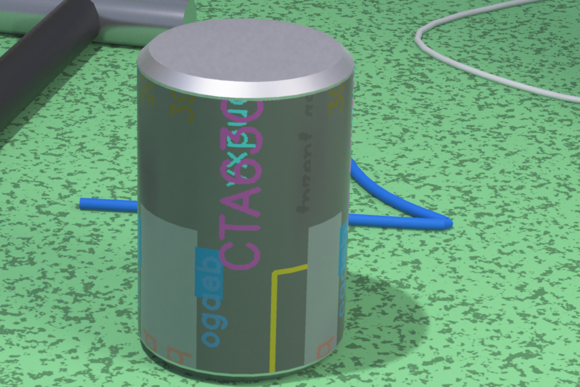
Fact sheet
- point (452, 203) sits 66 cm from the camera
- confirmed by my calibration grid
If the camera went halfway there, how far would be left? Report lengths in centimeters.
33 cm
